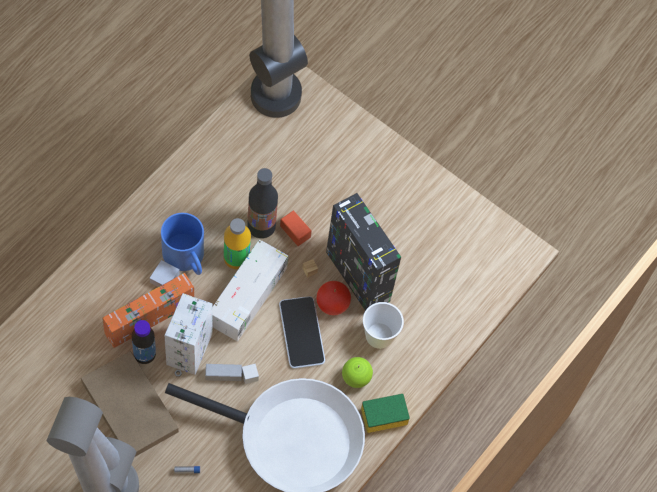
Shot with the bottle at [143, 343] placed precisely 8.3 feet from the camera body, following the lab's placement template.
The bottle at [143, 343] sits 8.3 feet from the camera.
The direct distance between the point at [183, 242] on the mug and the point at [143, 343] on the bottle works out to 0.8 feet.
